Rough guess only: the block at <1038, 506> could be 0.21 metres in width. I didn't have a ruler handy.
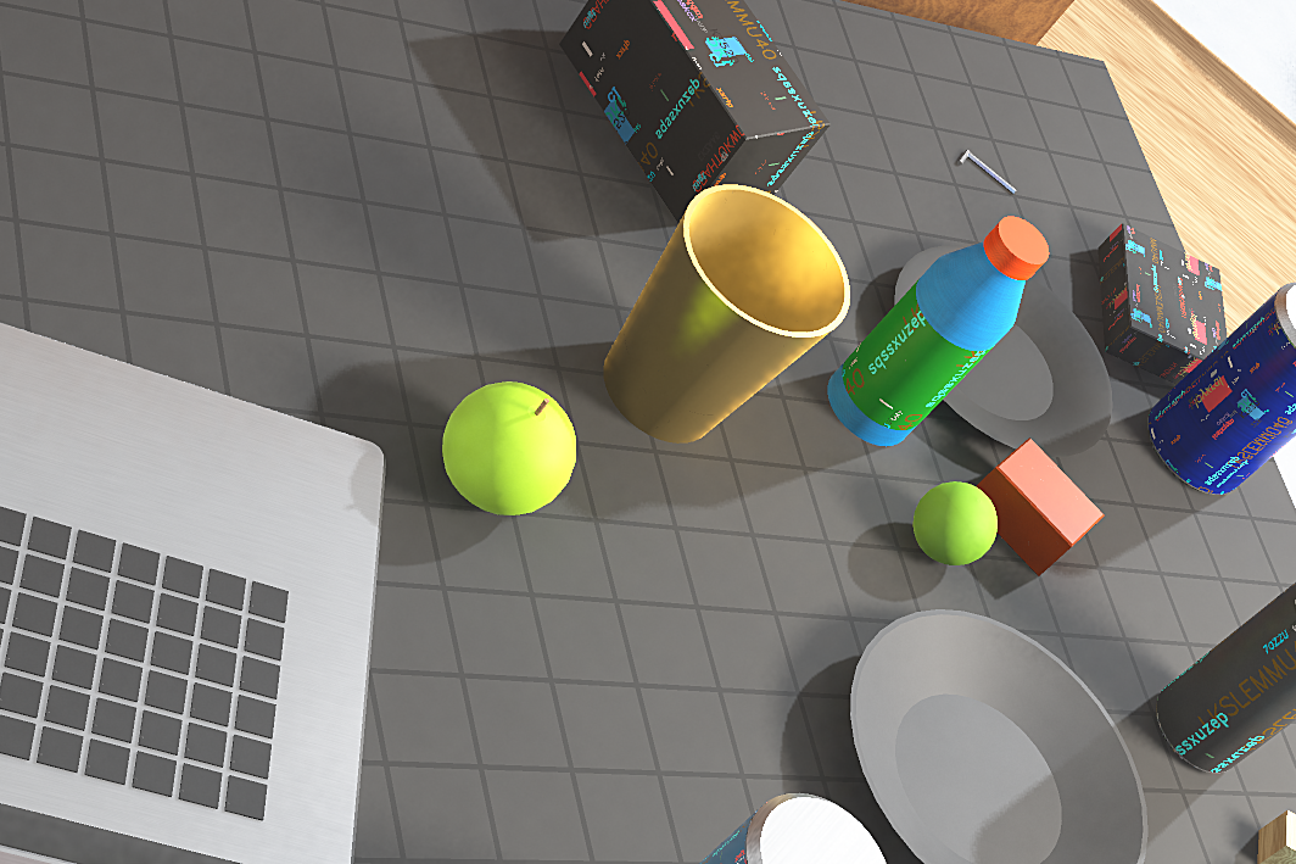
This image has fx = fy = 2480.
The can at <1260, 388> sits 1.35 metres from the camera.
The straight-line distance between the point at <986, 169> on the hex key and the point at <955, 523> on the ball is 0.33 metres.
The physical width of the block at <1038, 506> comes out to 0.06 metres.
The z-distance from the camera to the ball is 1.24 metres.
